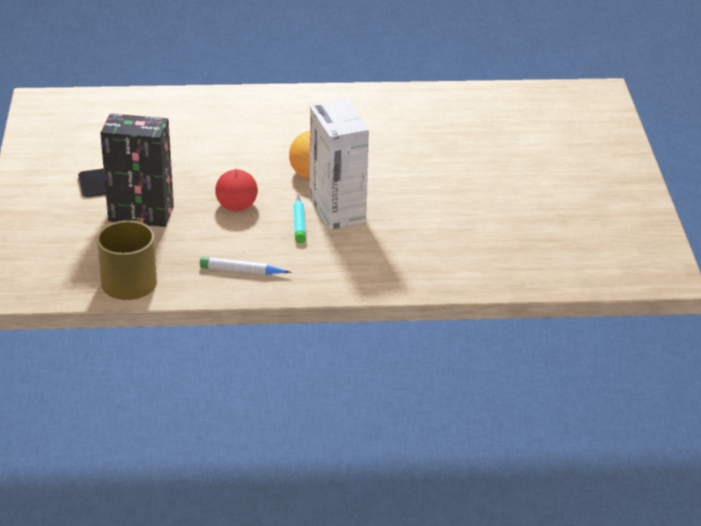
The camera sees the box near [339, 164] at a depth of 2.31 meters.
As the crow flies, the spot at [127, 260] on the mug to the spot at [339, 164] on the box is 0.35 meters.
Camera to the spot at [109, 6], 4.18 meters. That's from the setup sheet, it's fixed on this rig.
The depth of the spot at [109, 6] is 4.18 meters.
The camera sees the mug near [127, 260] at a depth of 2.01 meters.
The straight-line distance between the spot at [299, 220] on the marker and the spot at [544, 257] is 0.34 meters.
